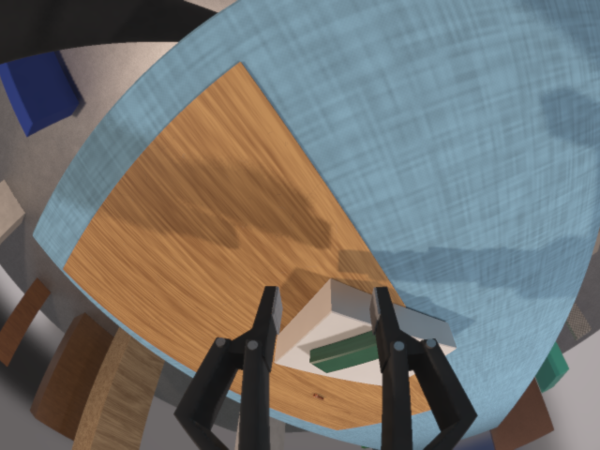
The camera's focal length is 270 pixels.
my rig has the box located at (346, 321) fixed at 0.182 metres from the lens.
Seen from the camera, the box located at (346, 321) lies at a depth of 0.182 metres.
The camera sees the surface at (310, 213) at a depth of 0.171 metres.
